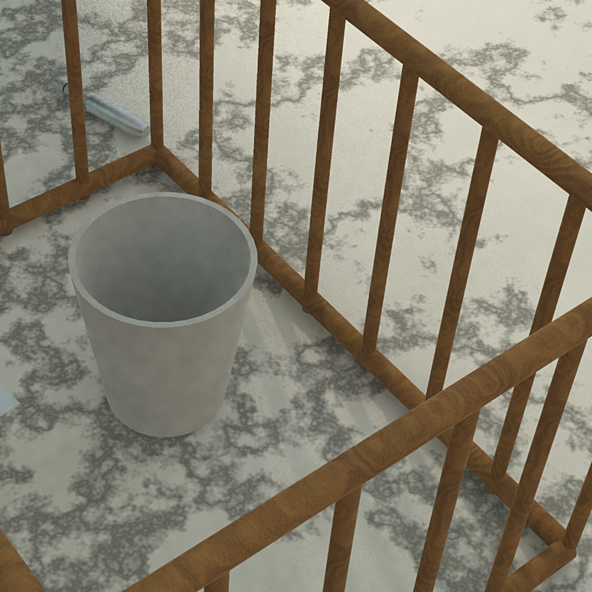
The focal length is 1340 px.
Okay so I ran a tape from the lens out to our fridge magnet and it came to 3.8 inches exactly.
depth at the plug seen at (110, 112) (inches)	30.7
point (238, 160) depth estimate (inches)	30.5
